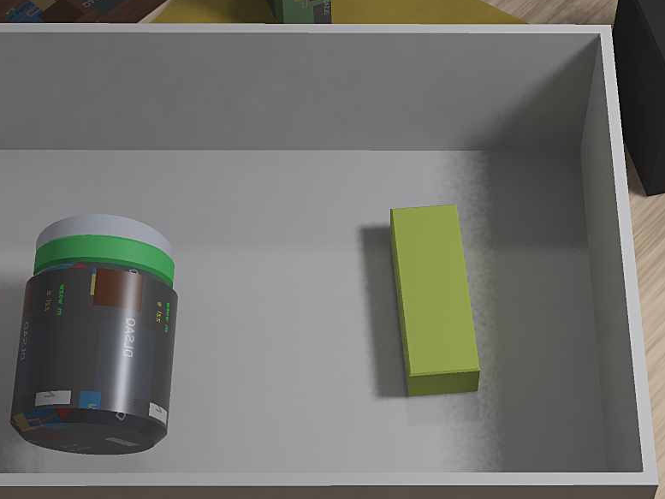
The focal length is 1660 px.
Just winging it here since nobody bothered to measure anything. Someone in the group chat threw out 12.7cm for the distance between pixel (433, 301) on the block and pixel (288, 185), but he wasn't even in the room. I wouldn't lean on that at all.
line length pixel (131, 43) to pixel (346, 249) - 18.4cm.
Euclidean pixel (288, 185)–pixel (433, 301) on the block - 14cm.
